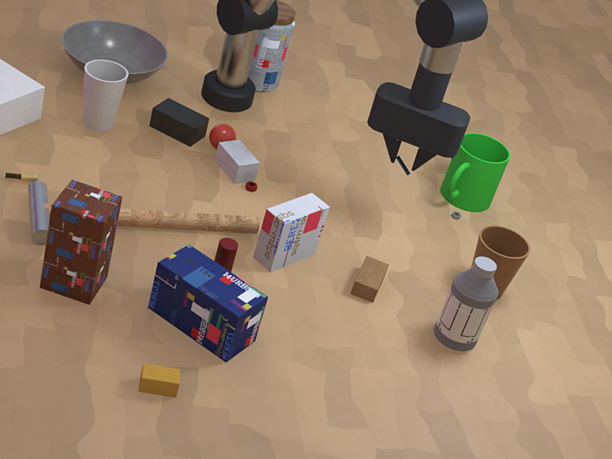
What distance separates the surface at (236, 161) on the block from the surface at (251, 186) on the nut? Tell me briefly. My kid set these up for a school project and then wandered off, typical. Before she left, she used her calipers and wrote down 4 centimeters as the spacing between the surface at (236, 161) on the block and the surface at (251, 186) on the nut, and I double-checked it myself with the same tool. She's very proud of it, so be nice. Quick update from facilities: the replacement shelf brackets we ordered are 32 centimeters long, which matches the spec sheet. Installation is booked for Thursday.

From what you told me, 4 centimeters.

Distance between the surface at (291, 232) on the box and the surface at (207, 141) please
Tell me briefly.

Straight line: 30 centimeters.

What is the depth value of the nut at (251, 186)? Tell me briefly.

It's 161 centimeters away.

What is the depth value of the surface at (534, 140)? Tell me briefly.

The camera is 195 centimeters from the surface at (534, 140).

